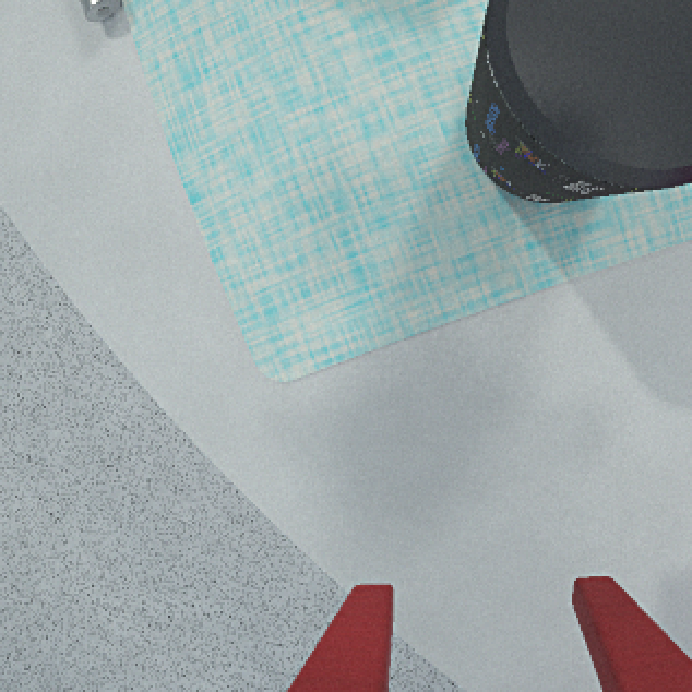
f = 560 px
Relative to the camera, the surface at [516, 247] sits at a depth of 0.223 meters.
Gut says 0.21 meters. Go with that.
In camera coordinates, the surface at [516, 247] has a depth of 0.223 meters.
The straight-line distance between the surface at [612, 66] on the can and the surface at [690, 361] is 0.174 meters.
